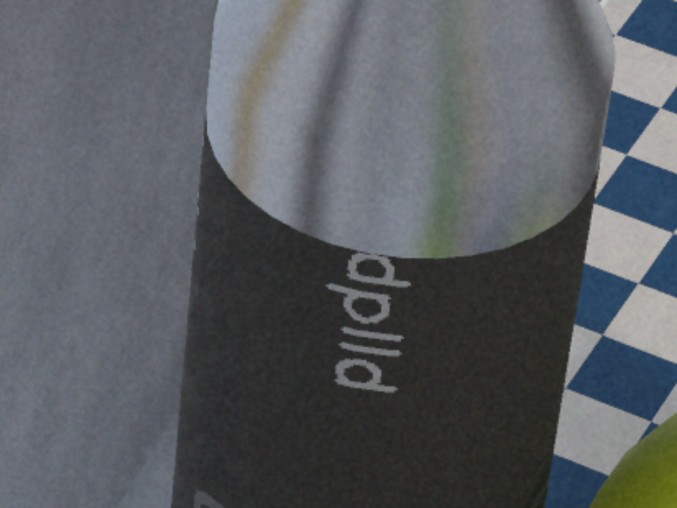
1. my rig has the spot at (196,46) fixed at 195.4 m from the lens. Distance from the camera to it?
195.4 m can't be right. It looks like about 195.4 cm.
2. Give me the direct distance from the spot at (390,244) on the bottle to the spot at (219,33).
about 3.8 cm
